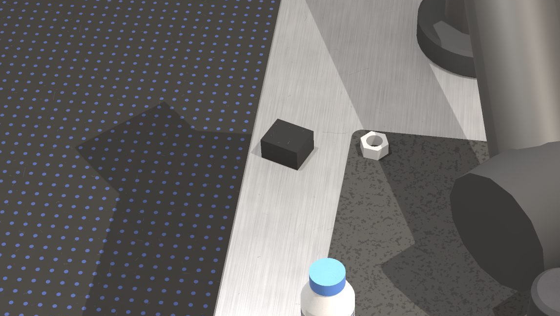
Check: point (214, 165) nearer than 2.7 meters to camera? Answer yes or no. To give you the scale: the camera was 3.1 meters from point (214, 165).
No.

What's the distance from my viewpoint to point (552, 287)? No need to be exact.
1.25 meters.

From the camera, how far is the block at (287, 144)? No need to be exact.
1.63 meters.

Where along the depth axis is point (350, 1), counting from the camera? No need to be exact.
1.9 meters.

